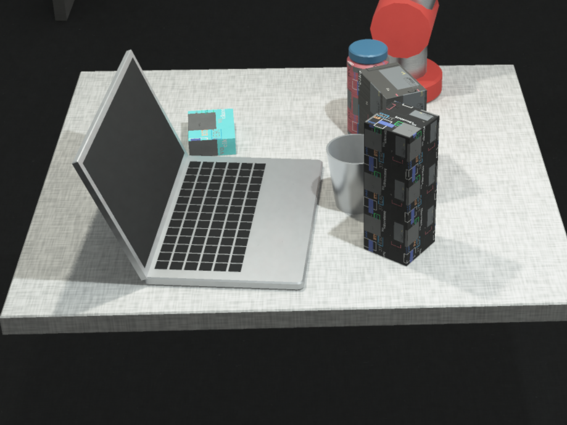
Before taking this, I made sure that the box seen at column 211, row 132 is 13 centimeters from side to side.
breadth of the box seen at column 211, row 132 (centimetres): 13
